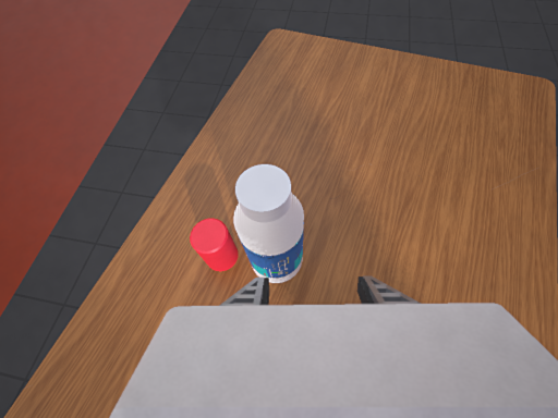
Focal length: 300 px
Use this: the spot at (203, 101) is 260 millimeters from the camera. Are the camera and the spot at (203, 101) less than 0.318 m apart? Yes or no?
Yes.

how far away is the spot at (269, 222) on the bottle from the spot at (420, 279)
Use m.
0.109 m.

